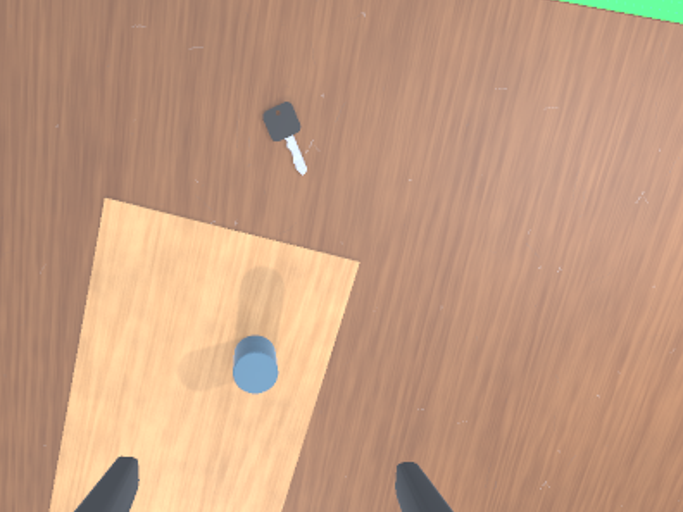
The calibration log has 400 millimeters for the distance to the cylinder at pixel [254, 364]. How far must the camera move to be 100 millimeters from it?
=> It works out to 300 millimeters.
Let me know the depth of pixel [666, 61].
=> The camera is 458 millimeters from pixel [666, 61].
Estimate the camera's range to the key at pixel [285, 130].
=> 405 millimeters from the camera.
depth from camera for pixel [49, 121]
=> 370 millimeters from the camera.
